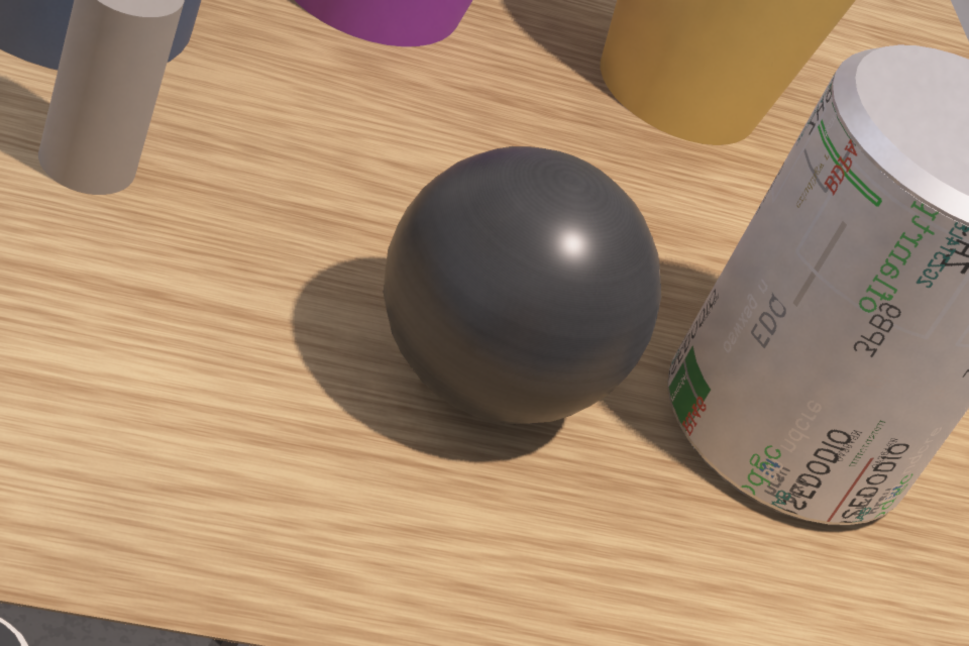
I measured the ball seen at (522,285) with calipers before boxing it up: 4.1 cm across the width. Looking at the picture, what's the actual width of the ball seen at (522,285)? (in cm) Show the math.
True size ≈ 4.1 cm (from the question)
Answer: 4.1 cm
